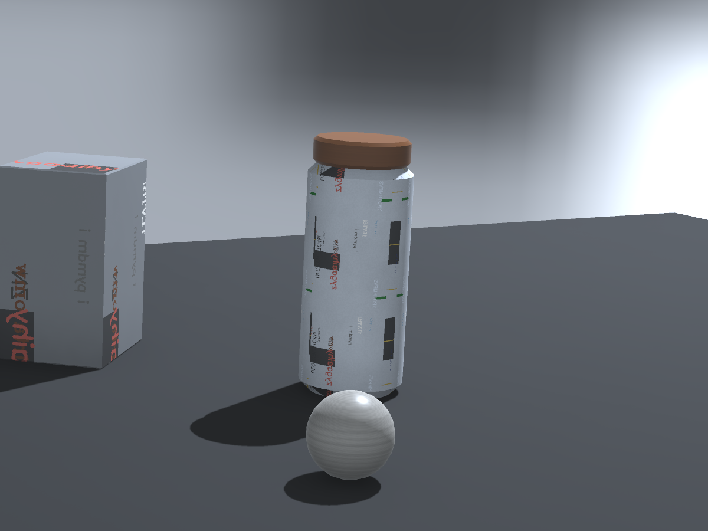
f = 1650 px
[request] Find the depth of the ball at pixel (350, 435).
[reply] 77 cm
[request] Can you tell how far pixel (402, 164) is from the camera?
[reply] 92 cm
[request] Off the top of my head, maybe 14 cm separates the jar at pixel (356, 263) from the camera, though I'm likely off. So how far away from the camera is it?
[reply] 91 cm
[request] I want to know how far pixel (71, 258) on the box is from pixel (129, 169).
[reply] 7 cm
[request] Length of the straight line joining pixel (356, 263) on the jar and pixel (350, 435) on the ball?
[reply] 17 cm
